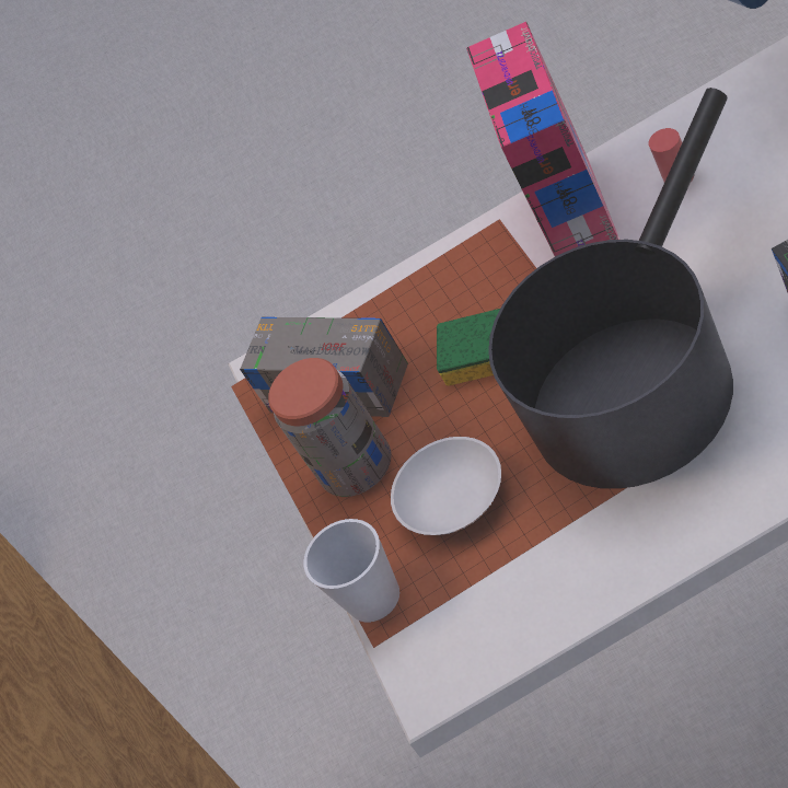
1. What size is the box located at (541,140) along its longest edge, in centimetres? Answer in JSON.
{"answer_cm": 22}
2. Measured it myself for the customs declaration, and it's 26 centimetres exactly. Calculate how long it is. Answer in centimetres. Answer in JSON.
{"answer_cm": 26}
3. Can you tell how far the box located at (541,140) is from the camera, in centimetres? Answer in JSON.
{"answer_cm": 232}
